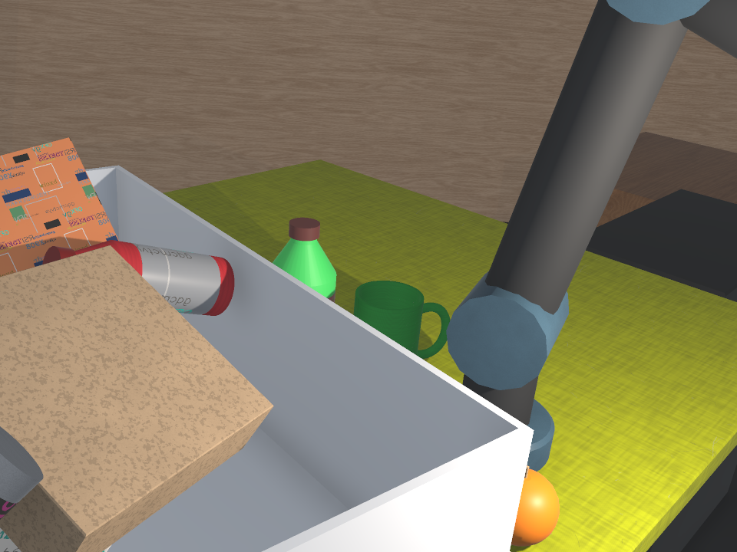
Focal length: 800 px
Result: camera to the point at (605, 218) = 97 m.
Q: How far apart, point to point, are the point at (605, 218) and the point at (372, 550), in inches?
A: Looks like 86.8 in.
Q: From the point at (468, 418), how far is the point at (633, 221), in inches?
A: It comes to 48 in.
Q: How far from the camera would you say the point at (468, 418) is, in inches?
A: About 20.4 in.
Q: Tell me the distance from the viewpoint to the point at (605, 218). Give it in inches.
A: It looks closer to 97.4 in, so I'd double-check that 97 m.
